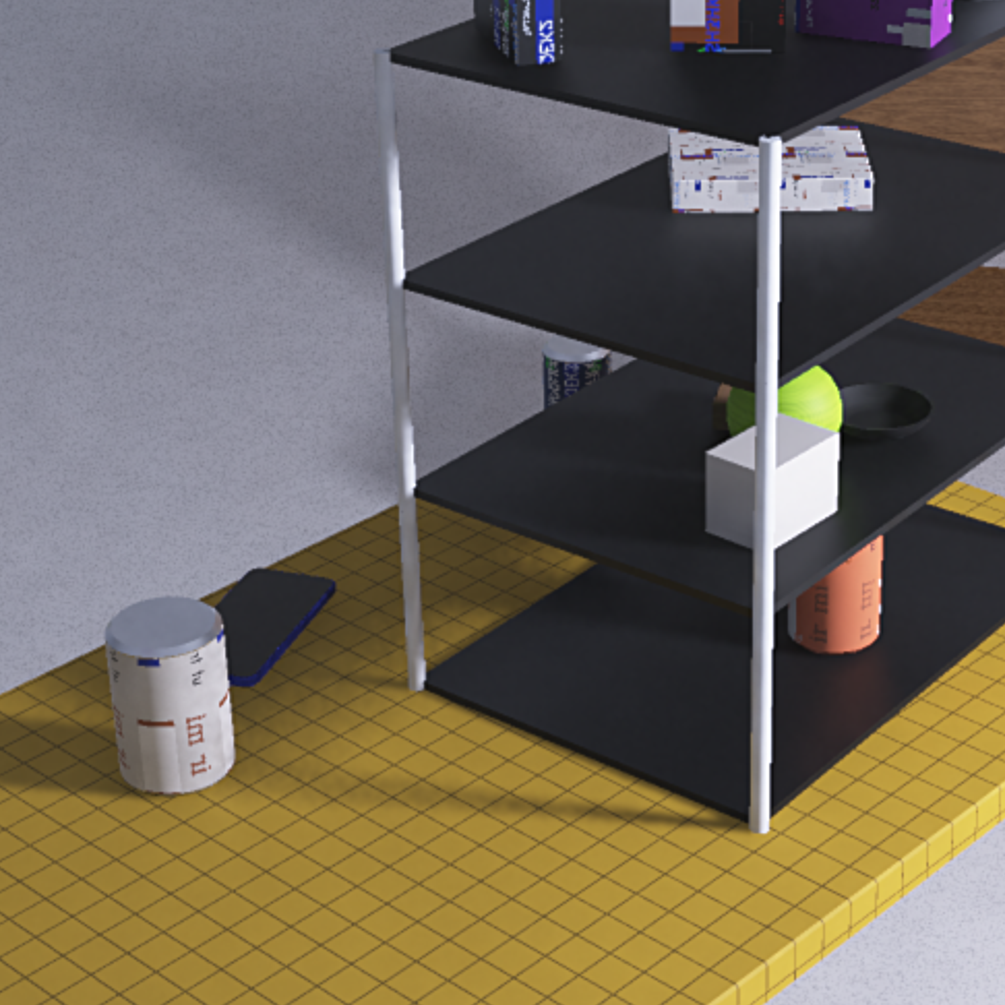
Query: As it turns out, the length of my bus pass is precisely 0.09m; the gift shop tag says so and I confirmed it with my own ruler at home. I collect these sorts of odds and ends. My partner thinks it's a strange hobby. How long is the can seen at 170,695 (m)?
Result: approximately 0.13m
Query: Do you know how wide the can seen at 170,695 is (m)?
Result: approximately 0.07m
